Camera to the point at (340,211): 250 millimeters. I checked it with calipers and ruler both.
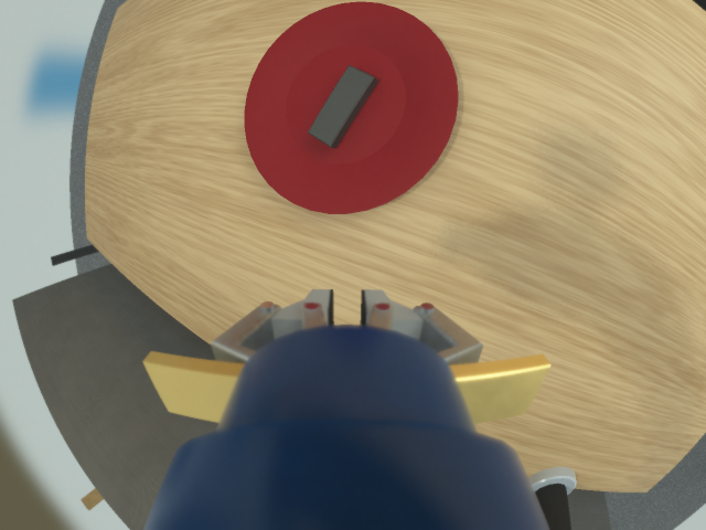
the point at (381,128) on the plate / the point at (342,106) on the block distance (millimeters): 39
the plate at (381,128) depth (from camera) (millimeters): 229
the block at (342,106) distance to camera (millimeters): 220
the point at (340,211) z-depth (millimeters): 250
